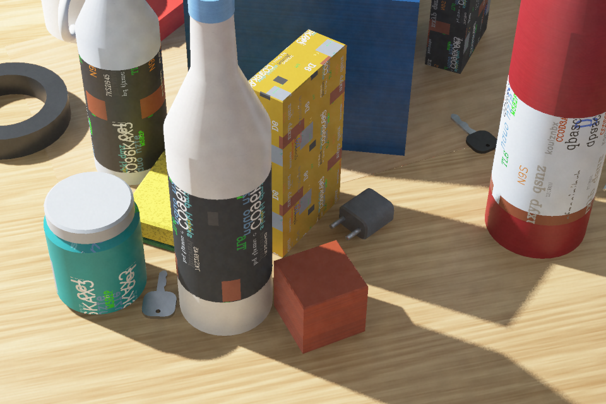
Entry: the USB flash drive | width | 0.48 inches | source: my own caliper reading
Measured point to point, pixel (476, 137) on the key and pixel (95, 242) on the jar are 16 inches apart.
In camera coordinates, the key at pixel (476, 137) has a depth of 43 inches.
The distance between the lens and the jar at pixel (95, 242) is 35 inches.
